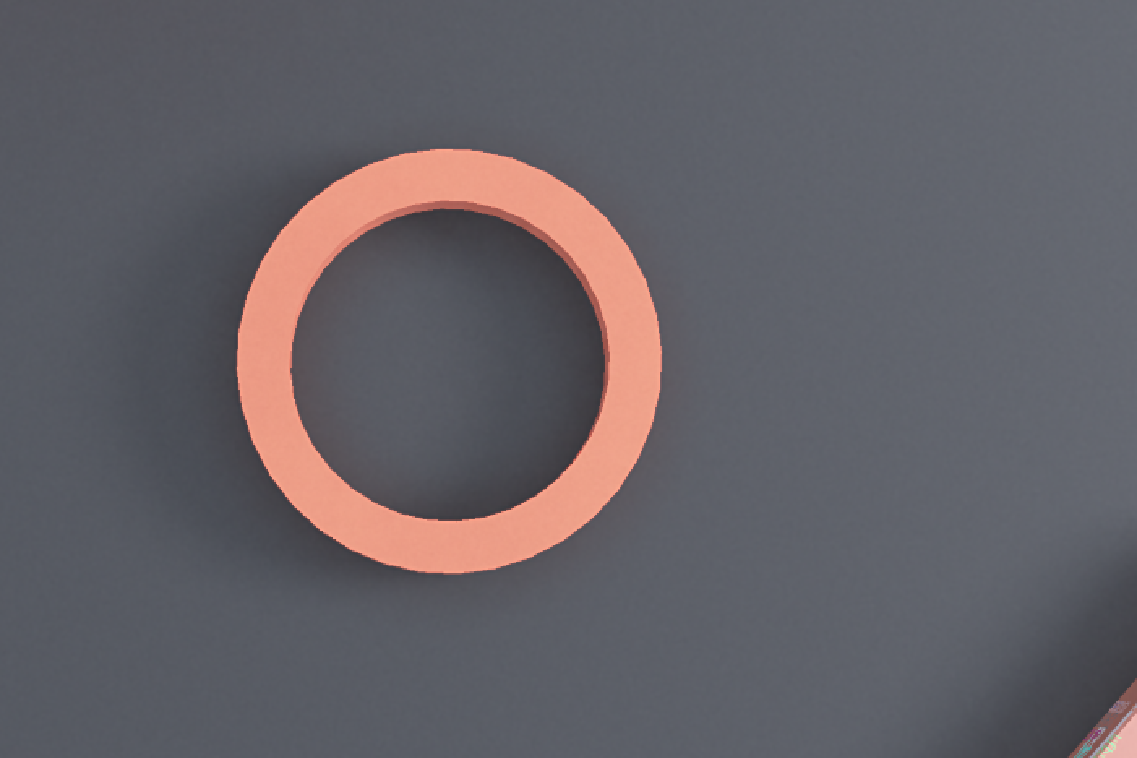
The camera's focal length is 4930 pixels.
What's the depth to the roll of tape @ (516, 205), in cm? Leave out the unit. 116.8
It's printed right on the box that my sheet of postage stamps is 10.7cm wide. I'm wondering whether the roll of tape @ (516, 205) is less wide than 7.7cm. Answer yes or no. no
